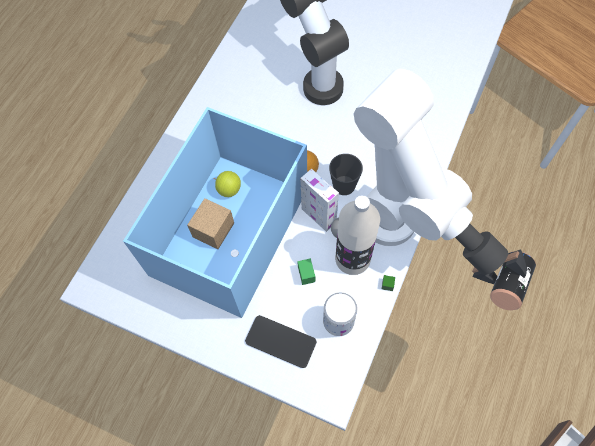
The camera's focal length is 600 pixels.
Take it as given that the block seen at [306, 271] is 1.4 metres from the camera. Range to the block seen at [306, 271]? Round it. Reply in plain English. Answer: In camera coordinates, the block seen at [306, 271] has a depth of 1.4 metres.
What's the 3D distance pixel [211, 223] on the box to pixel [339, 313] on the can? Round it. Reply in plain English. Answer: Going straight from pixel [211, 223] on the box to pixel [339, 313] on the can covers 0.4 metres.
